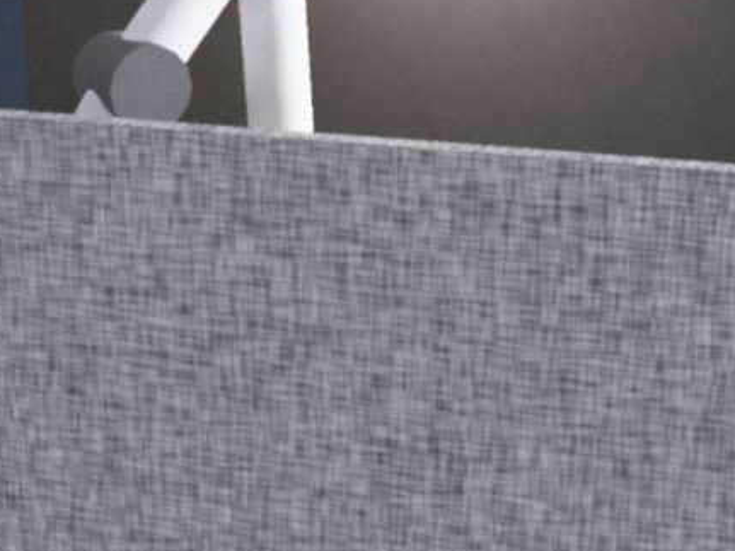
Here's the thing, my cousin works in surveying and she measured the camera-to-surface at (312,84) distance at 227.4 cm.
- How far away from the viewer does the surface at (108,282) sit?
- 124.8 cm.
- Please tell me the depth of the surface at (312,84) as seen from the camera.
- 227.4 cm.
